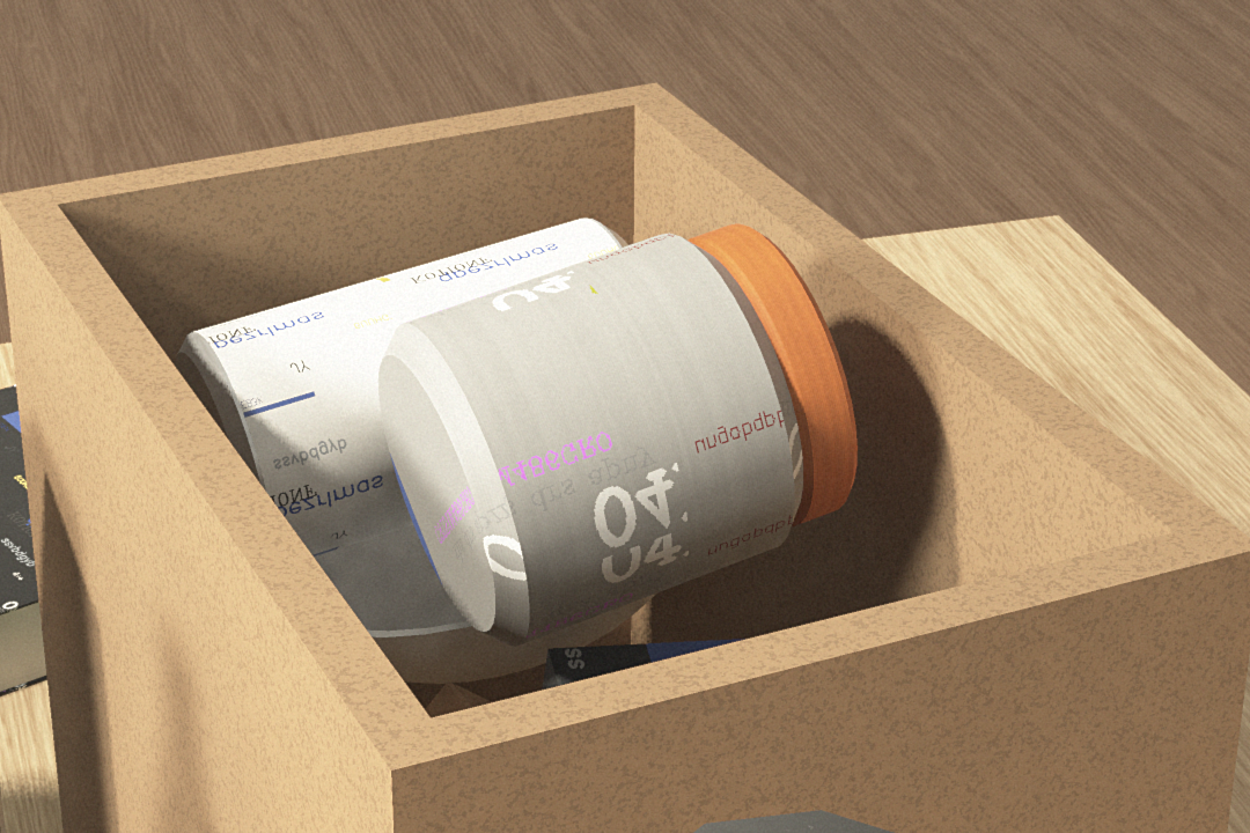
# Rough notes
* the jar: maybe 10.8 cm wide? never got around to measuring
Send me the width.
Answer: About 8.1 cm
